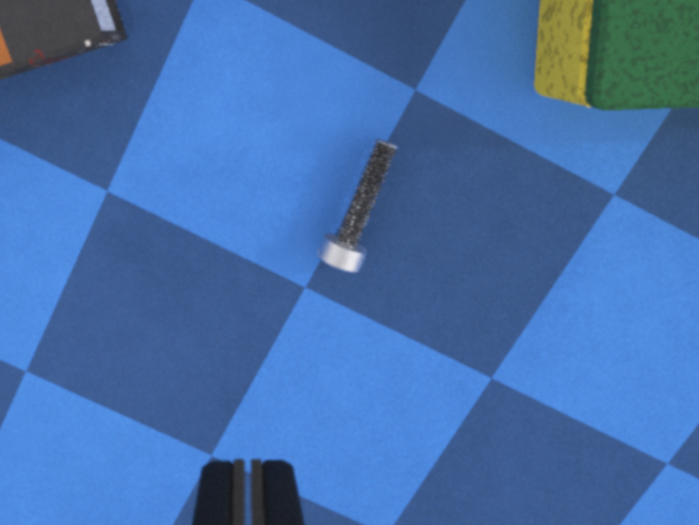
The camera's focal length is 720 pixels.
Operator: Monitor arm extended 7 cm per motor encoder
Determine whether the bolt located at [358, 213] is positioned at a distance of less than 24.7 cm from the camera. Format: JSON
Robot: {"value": true}
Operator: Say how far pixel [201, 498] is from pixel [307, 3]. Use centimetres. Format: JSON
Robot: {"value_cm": 11.7}
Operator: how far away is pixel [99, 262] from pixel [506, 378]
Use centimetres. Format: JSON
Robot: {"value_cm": 11.3}
